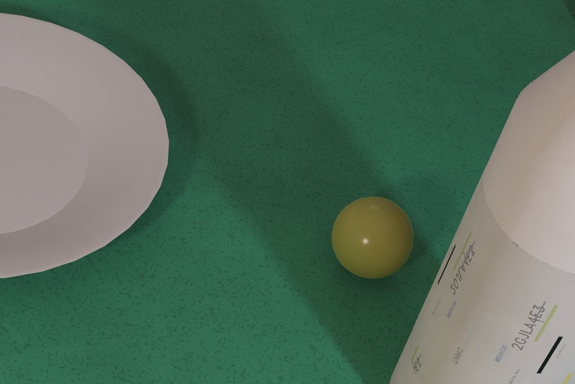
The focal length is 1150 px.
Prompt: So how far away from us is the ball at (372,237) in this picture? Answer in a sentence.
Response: Relative to the camera, the ball at (372,237) sits at a depth of 22.8 inches.

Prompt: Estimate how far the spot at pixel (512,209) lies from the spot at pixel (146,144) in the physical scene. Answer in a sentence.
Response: Measured point to point, the spot at pixel (146,144) and the spot at pixel (512,209) are 9.9 inches apart.

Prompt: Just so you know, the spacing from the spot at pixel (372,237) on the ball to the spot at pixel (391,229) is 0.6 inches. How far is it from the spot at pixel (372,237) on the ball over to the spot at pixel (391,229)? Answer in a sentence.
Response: The vector from the spot at pixel (372,237) on the ball to the spot at pixel (391,229) has a length of 0.6 inches.

